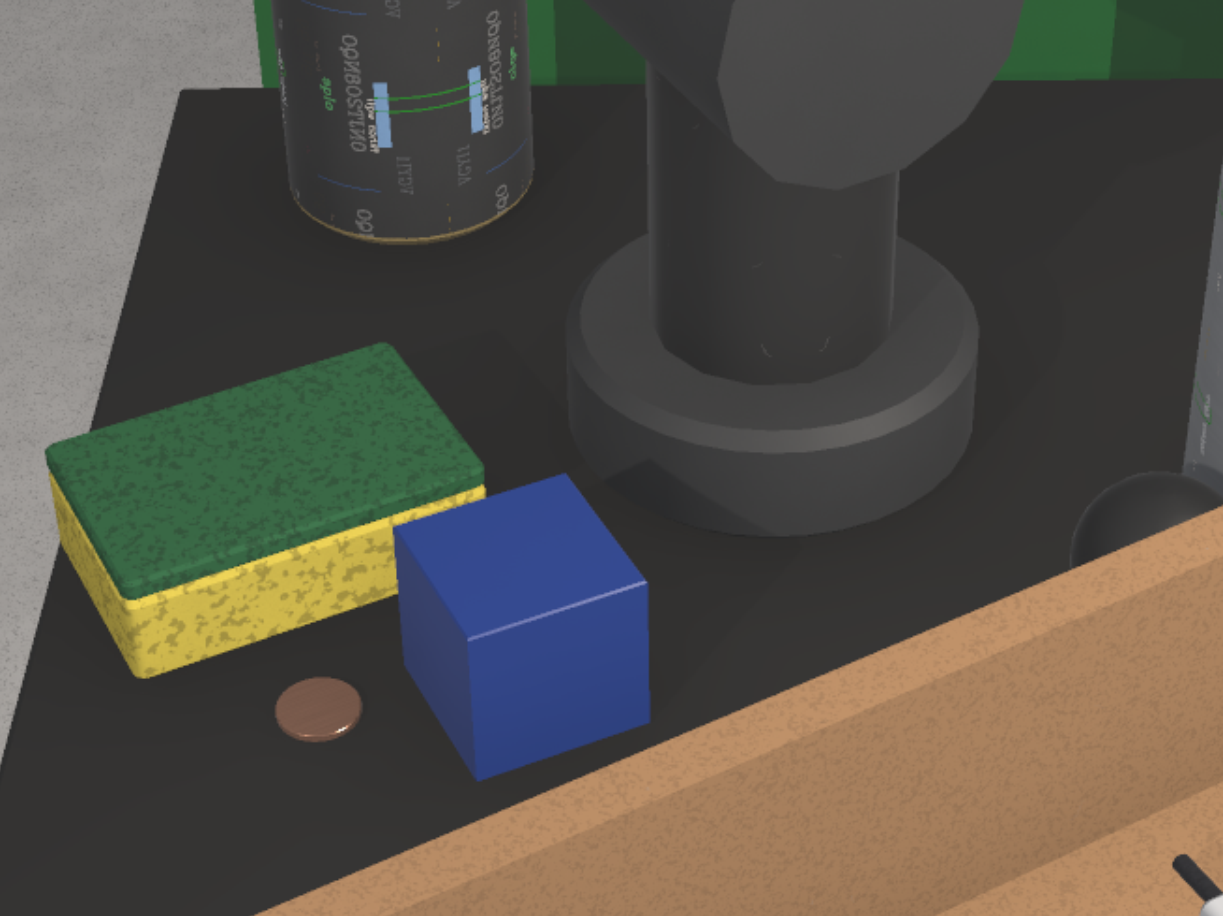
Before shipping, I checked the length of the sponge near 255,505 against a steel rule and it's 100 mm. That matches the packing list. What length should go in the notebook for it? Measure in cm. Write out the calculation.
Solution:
Real size = 10.0 cm (your figure)
So the length is 10.0 cm.
